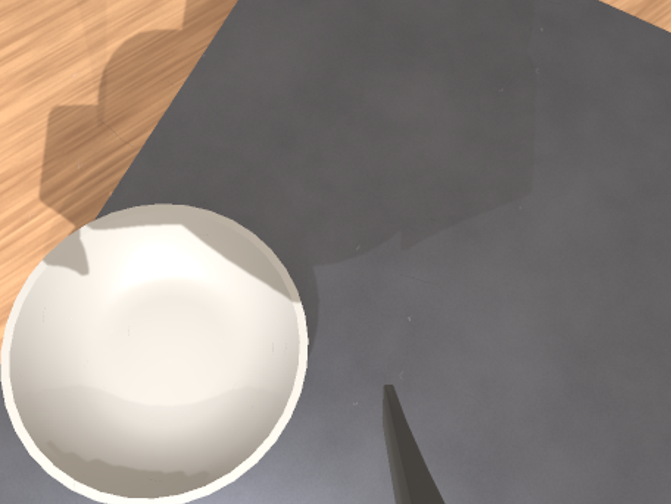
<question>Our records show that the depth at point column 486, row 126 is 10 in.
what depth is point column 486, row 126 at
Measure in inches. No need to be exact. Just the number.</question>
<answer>10</answer>
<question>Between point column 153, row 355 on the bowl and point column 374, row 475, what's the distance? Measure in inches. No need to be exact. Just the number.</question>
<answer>4</answer>
